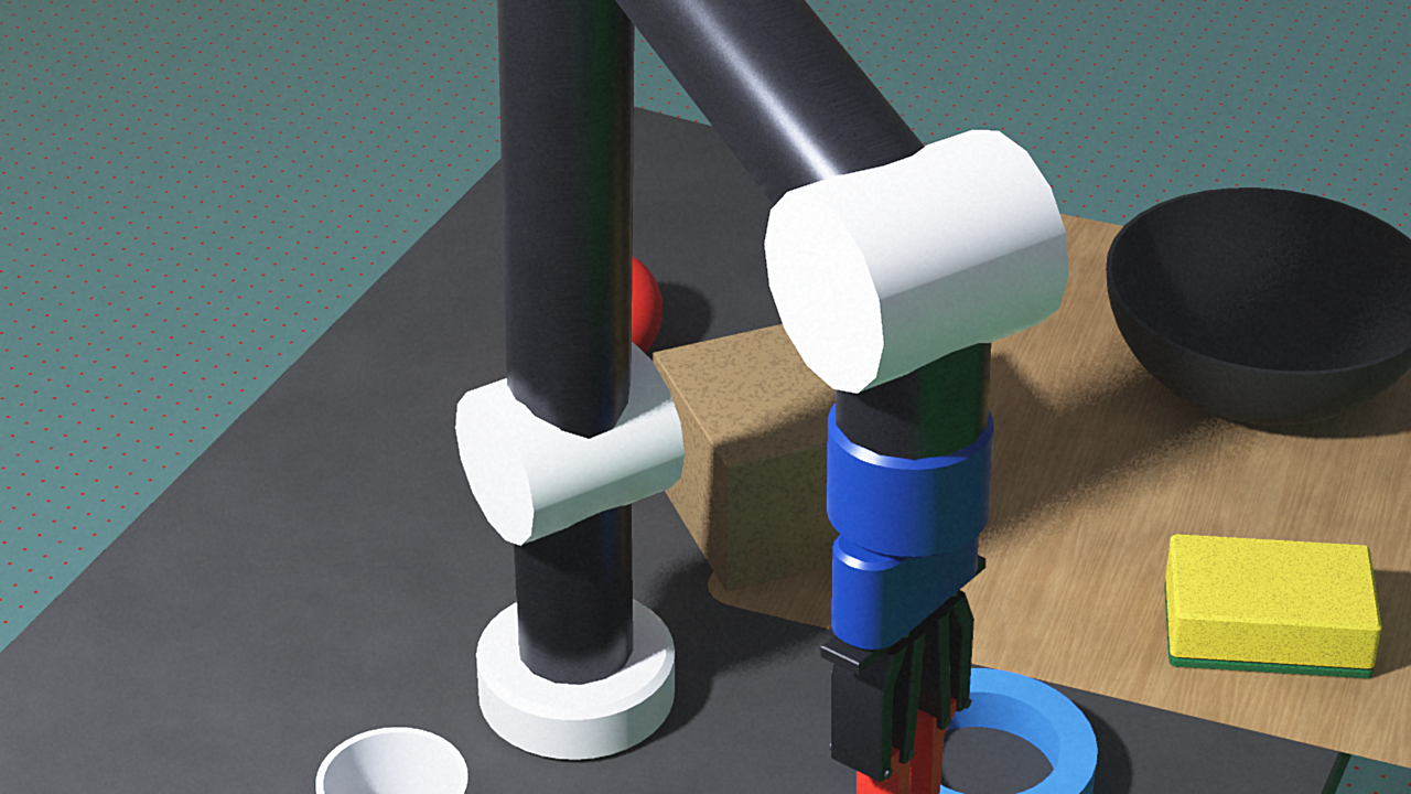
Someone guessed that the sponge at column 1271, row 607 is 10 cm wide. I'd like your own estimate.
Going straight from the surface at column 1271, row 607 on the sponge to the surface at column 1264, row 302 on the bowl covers 32 cm.
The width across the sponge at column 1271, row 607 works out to 7 cm.
